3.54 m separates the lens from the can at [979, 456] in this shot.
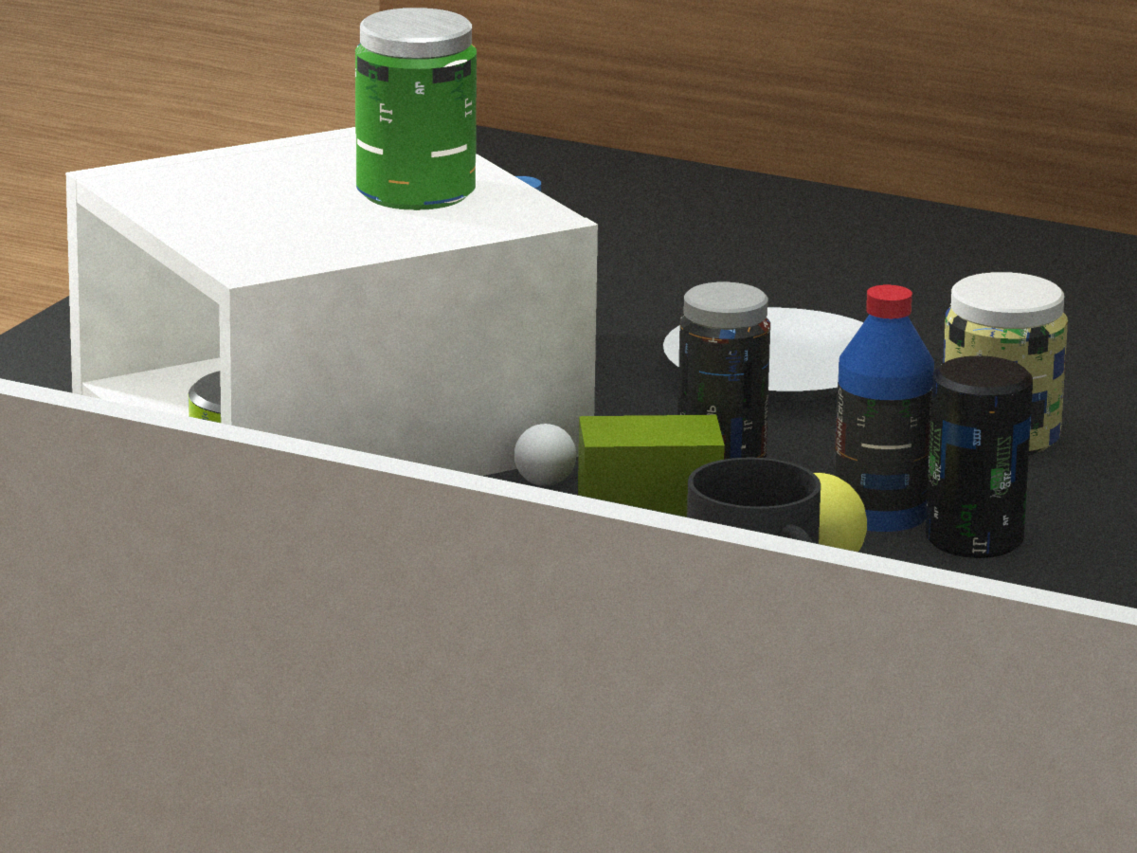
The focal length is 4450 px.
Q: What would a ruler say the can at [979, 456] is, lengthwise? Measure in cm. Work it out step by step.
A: Distance from the camera = 354.0 cm, as given
Endpoints: (974, 557), (984, 357)
Span in pixels = √((984 - 974)² + (557 - 357)²) = 200 px
Physical span = distance from the camera · span in pixels / focal length = 354.0 · 200 / 4450 = 15.9 cm
